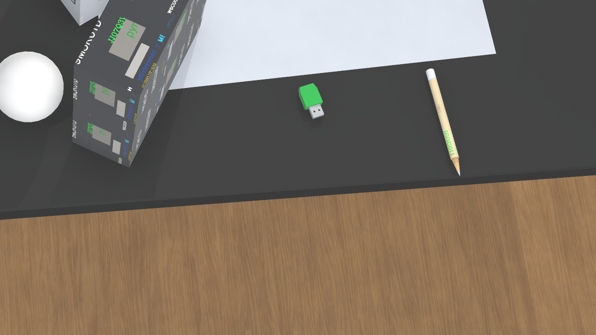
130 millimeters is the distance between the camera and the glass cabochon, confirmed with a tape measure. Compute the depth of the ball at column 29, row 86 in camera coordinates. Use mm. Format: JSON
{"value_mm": 1155}
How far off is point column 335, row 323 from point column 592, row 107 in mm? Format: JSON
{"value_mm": 818}
